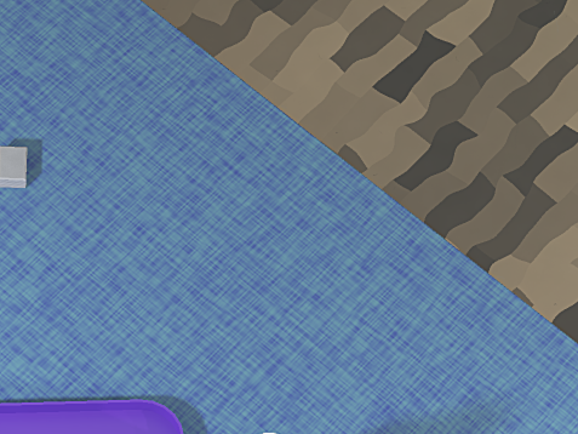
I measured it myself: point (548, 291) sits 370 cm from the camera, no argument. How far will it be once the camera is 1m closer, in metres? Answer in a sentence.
It works out to 2.7m.
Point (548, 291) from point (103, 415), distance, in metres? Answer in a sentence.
The 3D distance between point (548, 291) and point (103, 415) comes to 1.18m.
